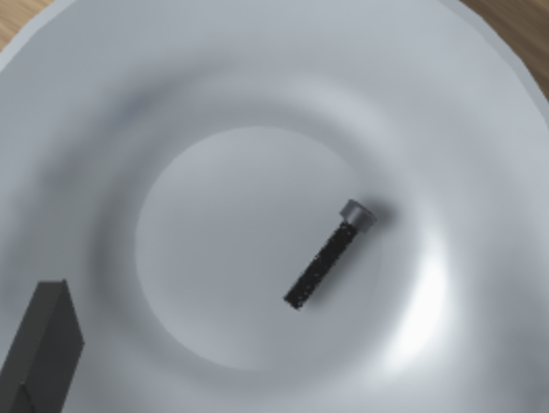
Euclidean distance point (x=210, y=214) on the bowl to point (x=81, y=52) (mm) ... 58
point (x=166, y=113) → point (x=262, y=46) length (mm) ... 31
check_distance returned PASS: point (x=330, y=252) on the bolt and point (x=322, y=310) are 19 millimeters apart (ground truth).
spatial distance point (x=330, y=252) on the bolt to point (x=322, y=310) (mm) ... 19
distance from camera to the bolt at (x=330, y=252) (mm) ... 231
